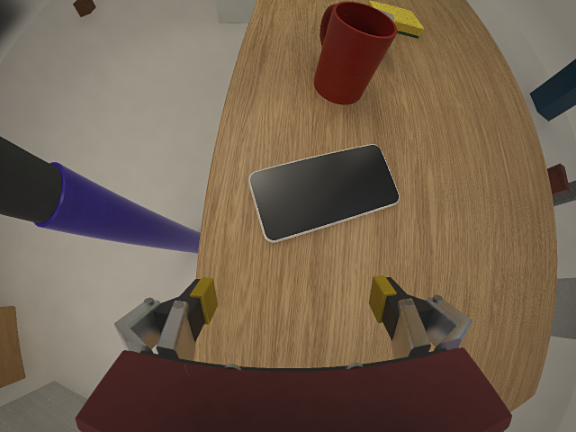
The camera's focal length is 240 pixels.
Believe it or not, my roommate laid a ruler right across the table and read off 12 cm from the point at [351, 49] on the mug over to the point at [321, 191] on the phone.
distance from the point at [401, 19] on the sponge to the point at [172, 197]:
87.2 cm.
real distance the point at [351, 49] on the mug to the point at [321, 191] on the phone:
12 cm.
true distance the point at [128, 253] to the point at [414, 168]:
94.9 cm.
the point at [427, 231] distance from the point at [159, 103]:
112.5 cm.
